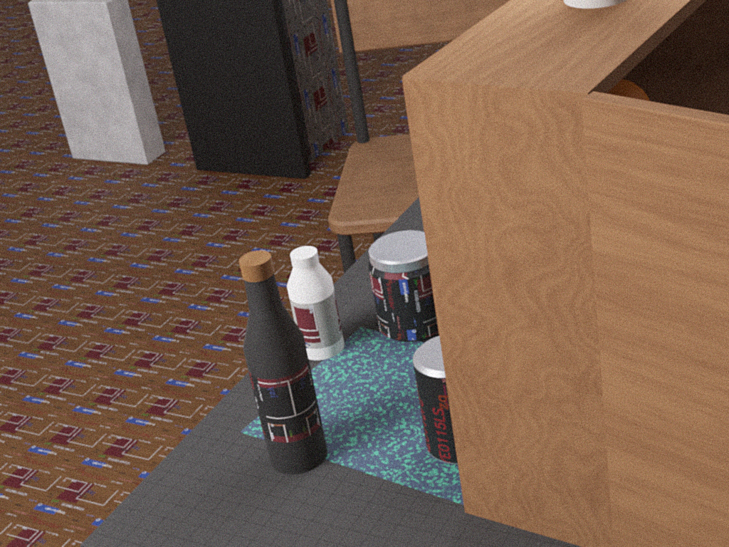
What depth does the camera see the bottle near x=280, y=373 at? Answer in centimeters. 117.1 centimeters
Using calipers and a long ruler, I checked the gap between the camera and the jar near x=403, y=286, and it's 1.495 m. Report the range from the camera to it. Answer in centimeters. 149.5 centimeters
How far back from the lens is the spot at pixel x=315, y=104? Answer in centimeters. 416.6 centimeters
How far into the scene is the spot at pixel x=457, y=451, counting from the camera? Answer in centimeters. 120.7 centimeters
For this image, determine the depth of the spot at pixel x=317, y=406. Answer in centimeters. 133.1 centimeters
